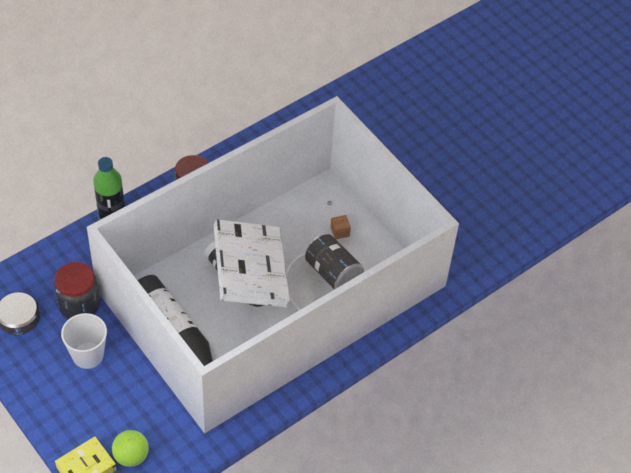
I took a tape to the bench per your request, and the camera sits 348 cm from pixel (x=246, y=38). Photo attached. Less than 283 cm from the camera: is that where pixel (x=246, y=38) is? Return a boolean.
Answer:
false
